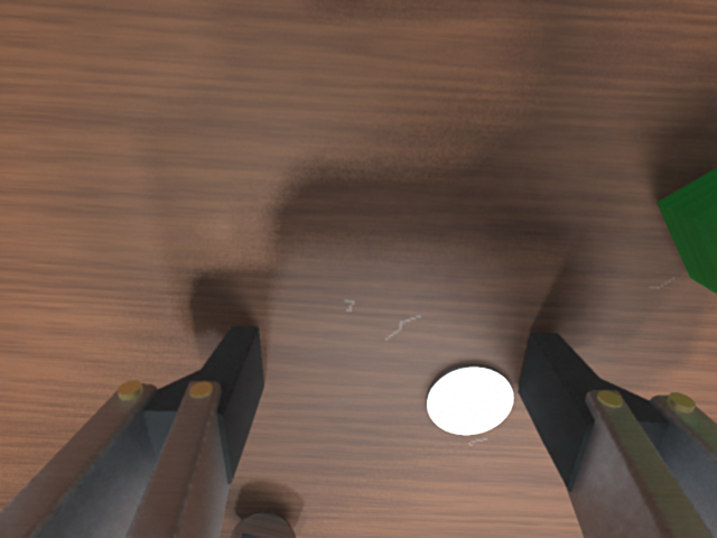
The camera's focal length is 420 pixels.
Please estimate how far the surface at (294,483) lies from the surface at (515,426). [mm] 77 mm
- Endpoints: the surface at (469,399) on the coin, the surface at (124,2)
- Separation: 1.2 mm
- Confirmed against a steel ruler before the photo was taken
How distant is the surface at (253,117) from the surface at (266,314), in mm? 52 mm
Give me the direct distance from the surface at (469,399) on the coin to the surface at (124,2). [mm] That 1.2 mm doesn't fit this picture. I'd estimate 130 mm.
